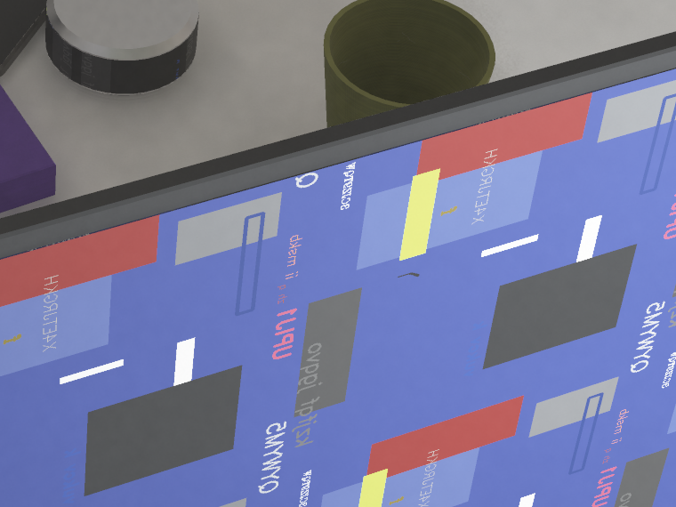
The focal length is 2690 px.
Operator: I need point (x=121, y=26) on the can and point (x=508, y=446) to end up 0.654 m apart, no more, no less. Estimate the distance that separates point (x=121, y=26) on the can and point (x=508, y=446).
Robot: Around 0.562 m.
